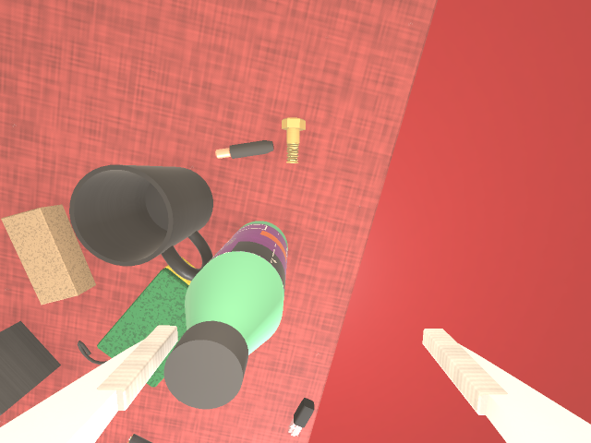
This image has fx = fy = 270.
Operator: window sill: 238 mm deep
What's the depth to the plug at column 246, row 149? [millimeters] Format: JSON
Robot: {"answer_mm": 246}
